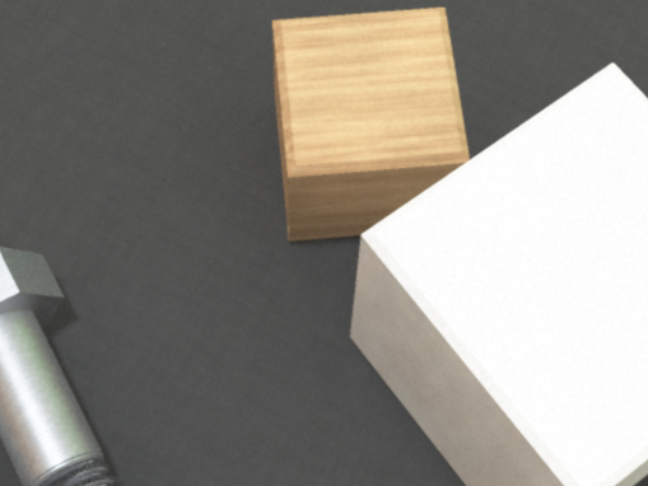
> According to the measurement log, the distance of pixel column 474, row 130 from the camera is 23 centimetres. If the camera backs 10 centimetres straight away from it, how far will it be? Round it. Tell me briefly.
That would be 33 centimetres.
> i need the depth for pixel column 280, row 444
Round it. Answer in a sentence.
Pixel column 280, row 444 has a depth from the camera of 21 centimetres.
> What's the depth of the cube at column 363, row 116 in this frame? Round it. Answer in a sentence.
The distance from the camera to the cube at column 363, row 116 is 20 centimetres.
